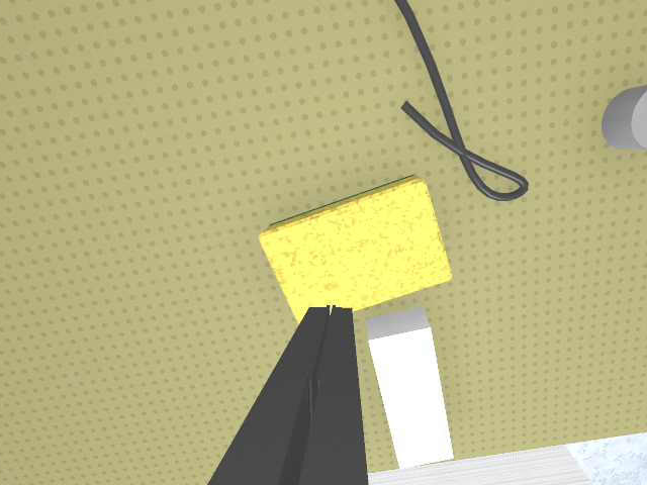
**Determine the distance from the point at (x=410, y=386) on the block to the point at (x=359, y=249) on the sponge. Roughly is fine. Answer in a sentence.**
It's about 0.11 m.

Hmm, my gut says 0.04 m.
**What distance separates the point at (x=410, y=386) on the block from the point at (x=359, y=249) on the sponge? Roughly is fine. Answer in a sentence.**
The distance is about 0.11 m.

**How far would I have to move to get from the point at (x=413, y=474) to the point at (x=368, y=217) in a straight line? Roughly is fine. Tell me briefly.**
0.58 m or so.

